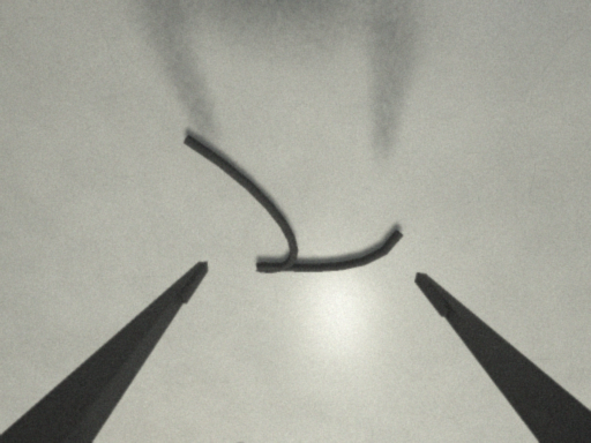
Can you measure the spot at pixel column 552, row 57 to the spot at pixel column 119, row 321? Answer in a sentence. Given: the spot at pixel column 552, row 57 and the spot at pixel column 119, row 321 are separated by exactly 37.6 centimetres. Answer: As the crow flies, the spot at pixel column 552, row 57 to the spot at pixel column 119, row 321 is 37.6 centimetres.
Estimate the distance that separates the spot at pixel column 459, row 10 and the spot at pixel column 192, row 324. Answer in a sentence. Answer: Taking depth into account, the spot at pixel column 459, row 10 and the spot at pixel column 192, row 324 are 29.7 centimetres apart.
